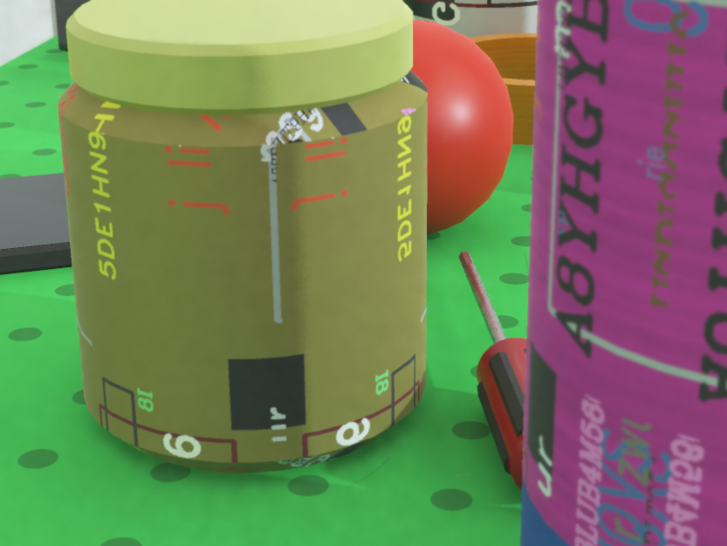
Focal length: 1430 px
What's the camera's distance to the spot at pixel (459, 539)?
11.8 inches
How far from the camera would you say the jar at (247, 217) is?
11.7 inches
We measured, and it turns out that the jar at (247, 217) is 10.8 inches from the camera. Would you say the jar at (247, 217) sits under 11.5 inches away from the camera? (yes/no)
yes
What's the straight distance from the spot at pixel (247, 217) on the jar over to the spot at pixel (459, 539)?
2.9 inches
